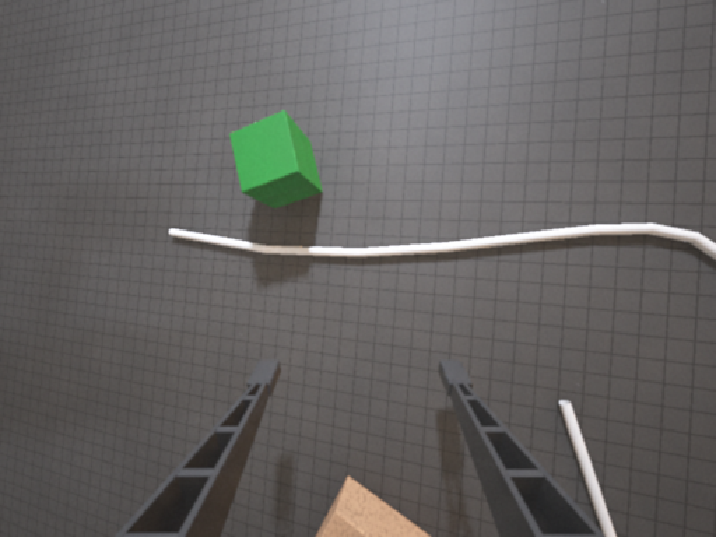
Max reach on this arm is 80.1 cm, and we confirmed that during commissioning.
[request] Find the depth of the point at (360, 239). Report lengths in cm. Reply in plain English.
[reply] The depth of the point at (360, 239) is 15.6 cm.
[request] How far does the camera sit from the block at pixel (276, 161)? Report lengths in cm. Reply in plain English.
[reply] The camera depth at the block at pixel (276, 161) is 13.3 cm.
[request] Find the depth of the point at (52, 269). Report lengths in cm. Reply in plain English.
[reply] Along the camera's viewing axis, the point at (52, 269) is 21.4 cm out.
